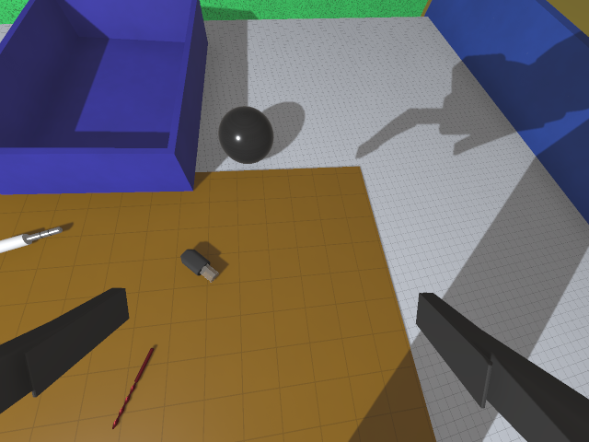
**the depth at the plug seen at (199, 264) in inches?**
It's 9.9 inches away.

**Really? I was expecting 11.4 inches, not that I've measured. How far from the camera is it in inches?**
It's about 9.9 inches away.

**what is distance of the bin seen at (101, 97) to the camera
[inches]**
That's 13.6 inches.

